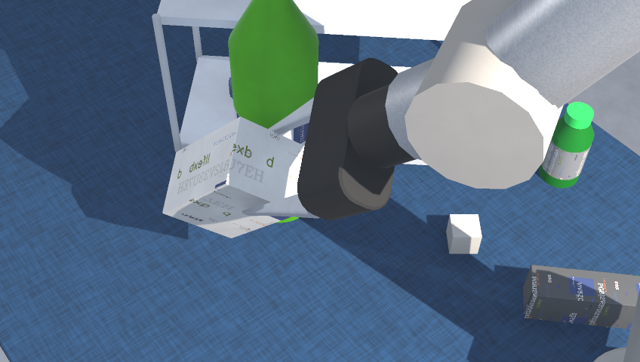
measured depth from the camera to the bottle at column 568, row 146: 37.7 in
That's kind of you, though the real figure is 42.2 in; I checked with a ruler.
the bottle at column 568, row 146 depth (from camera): 42.2 in
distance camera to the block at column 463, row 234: 40.7 in
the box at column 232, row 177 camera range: 33 in
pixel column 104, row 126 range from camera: 46.9 in
